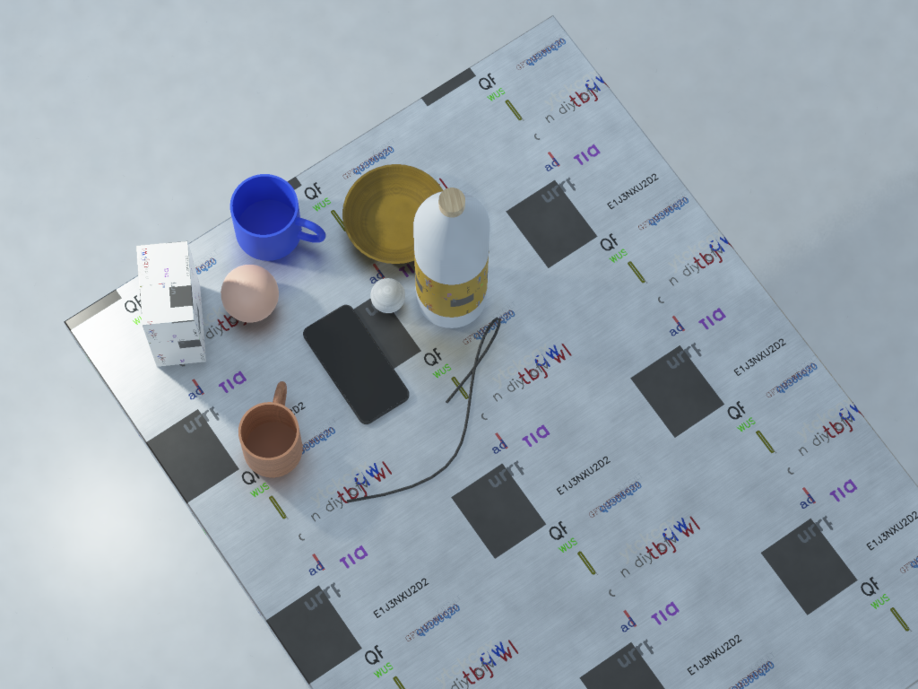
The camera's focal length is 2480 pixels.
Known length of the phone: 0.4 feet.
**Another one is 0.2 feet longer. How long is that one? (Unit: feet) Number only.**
0.6

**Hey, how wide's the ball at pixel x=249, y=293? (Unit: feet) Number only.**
0.2

